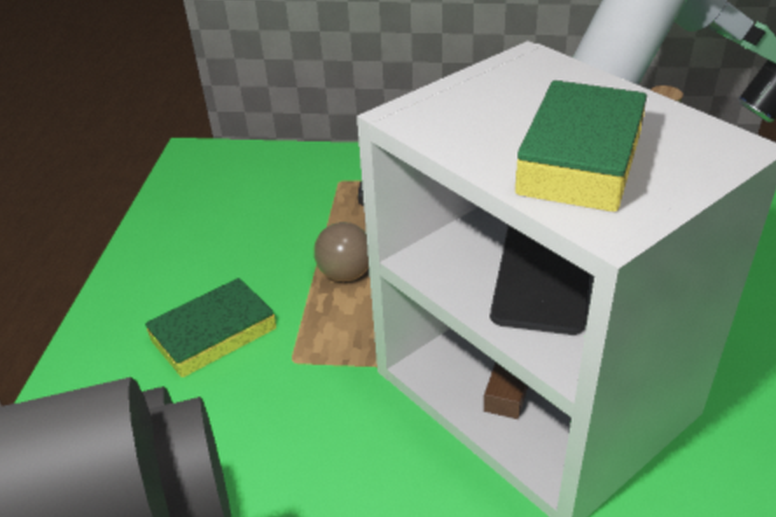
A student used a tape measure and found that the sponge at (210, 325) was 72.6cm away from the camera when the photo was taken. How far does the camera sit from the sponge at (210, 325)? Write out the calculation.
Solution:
Distance from the camera = 72.6 cm (from the question)
No estimate is needed, so the answer is 72.6 cm.
